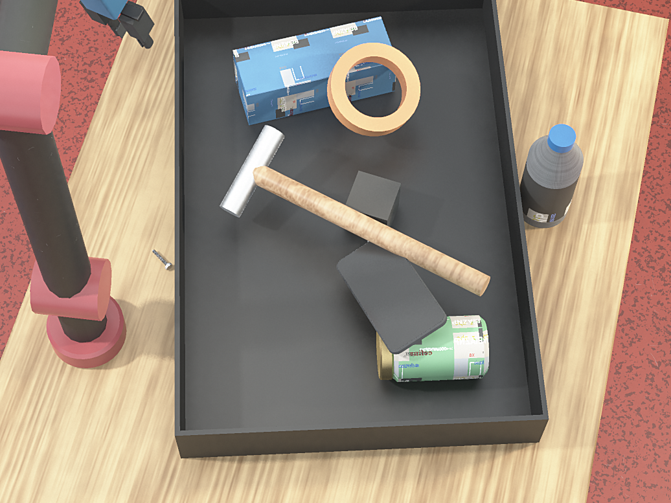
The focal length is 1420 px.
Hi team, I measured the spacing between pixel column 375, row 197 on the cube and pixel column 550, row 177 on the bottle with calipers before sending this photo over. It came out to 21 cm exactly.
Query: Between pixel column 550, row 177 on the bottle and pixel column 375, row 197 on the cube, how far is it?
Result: 21 cm
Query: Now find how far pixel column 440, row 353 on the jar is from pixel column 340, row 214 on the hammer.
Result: 20 cm
